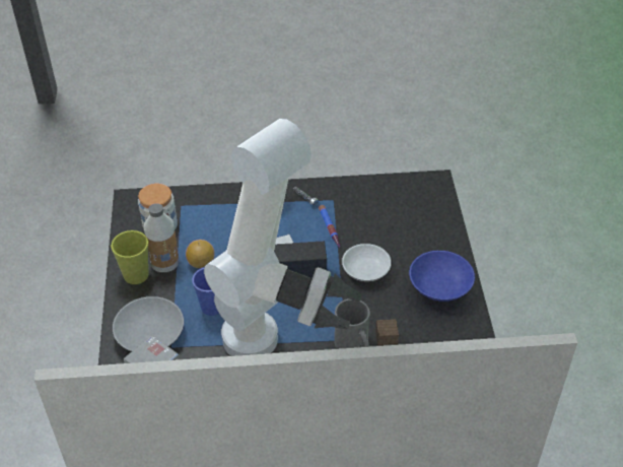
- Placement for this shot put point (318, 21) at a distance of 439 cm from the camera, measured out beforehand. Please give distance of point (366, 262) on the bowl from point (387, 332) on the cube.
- about 26 cm
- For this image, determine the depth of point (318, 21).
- 439 cm
